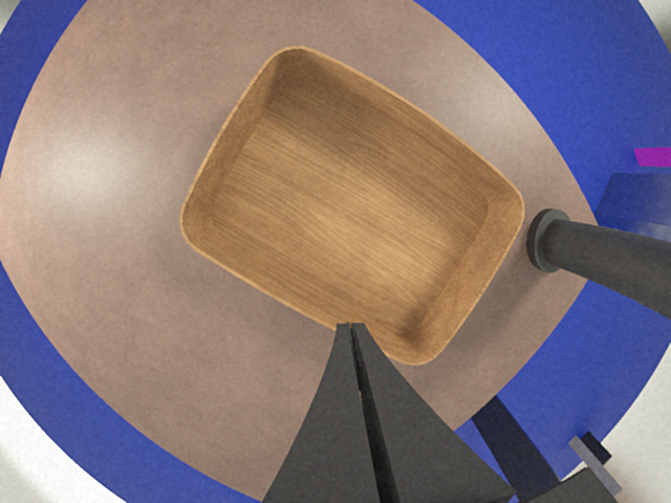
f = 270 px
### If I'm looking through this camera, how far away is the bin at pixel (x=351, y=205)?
29 cm

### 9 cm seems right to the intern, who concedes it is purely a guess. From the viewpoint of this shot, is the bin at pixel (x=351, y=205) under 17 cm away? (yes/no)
No

